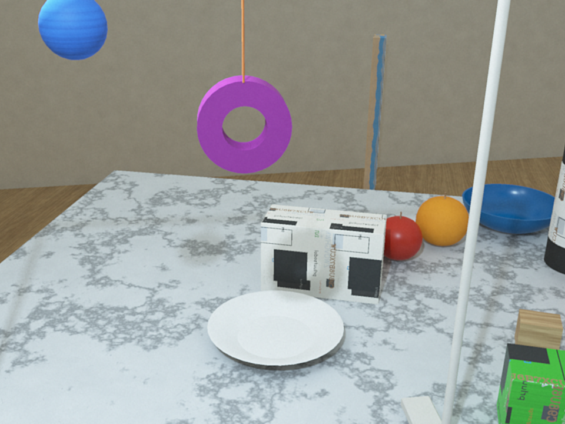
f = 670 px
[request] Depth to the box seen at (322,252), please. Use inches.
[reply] 34.1 inches
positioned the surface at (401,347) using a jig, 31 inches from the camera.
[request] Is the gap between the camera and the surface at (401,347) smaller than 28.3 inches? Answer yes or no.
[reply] no
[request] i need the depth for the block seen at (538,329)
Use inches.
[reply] 30.1 inches
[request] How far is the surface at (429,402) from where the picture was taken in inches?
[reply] 26.7 inches
